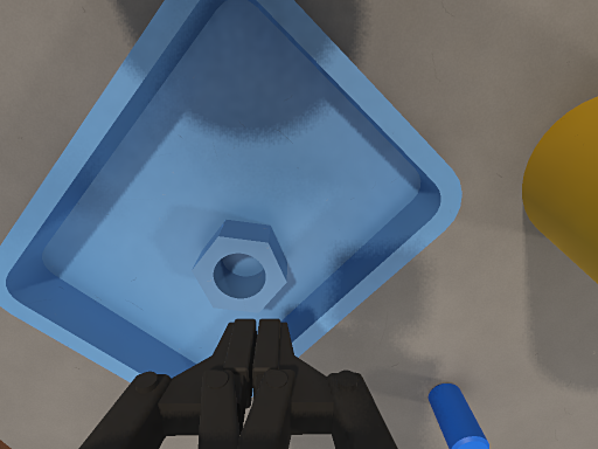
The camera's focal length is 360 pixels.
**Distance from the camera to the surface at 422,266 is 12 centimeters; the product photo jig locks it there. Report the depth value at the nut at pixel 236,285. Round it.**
11 centimeters

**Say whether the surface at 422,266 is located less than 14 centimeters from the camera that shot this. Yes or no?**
yes

